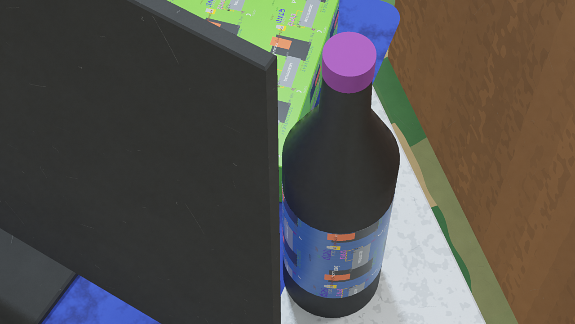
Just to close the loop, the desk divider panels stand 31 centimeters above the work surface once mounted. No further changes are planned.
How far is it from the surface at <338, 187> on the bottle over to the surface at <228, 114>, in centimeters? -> ~24.7 centimeters.
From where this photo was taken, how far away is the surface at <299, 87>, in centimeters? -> ~90.7 centimeters.
